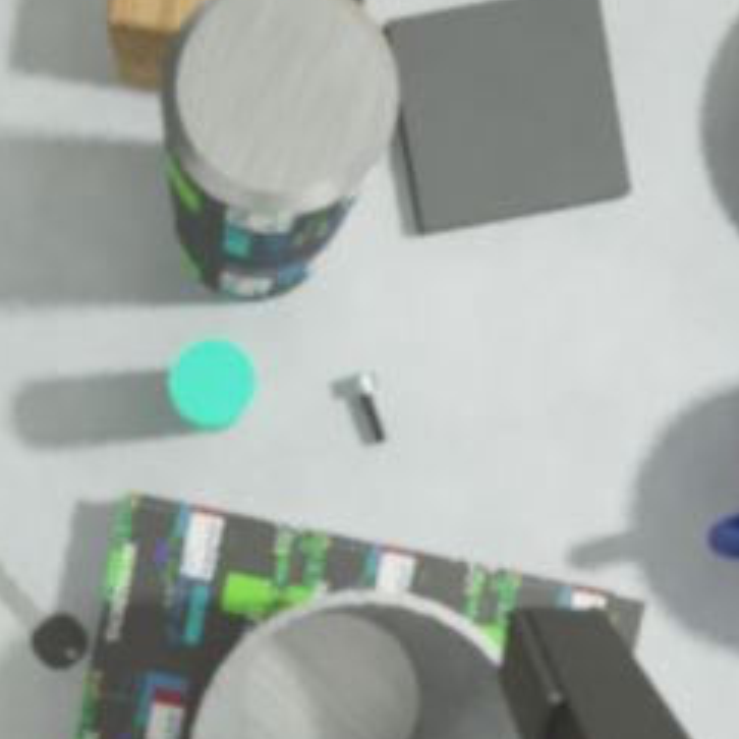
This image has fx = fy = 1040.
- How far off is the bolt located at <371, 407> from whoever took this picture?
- Around 36.2 cm
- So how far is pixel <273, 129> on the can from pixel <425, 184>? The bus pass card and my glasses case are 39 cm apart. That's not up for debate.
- Around 13.9 cm
